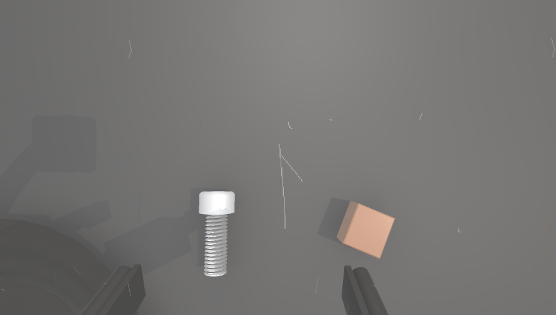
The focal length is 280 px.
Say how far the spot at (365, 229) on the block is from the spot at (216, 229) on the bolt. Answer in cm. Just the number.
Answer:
10.1
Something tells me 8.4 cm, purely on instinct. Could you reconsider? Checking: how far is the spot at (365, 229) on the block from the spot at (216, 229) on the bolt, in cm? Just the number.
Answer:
10.1
